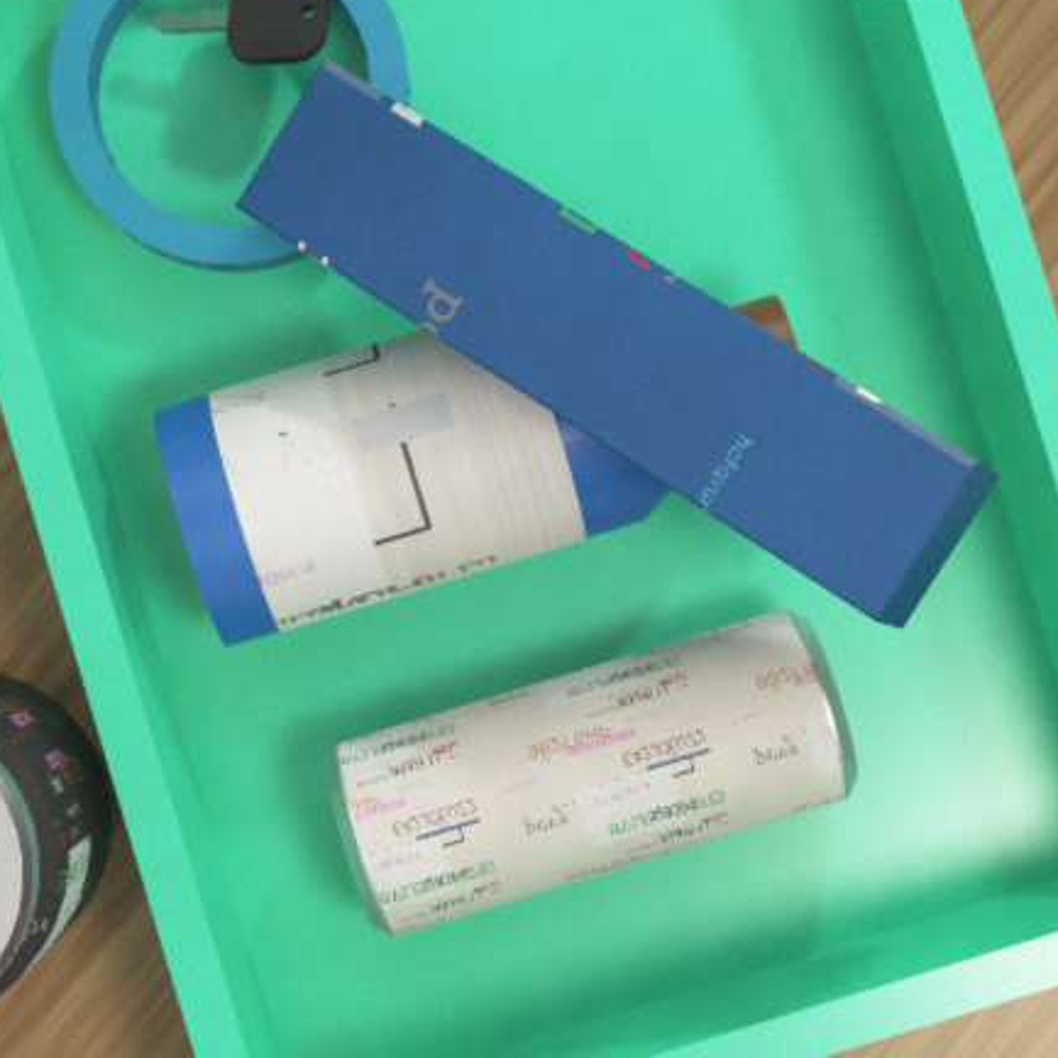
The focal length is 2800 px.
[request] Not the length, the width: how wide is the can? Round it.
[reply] Around 5 cm, I'd say.
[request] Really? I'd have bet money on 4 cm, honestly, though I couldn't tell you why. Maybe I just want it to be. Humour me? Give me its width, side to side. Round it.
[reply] Around 5 cm across.
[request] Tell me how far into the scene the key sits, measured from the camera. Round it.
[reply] I'd say 75 cm.
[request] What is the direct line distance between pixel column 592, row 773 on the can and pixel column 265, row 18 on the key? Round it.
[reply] They're about 22 cm apart.
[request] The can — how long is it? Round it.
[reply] I'd put the can at 13 cm.
